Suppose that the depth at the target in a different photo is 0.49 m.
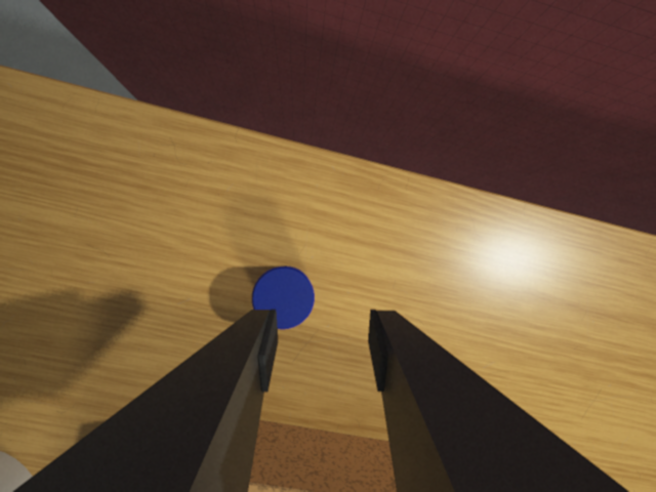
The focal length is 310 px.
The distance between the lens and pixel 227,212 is 0.23 m.
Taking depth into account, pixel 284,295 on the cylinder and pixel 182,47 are 0.5 m apart.
